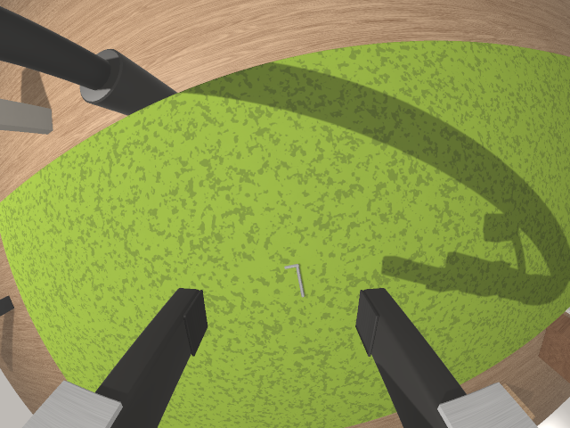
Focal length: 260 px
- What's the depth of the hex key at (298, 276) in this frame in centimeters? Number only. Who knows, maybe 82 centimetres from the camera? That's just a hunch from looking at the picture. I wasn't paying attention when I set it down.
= 33
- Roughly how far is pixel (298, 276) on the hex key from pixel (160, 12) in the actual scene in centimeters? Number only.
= 145
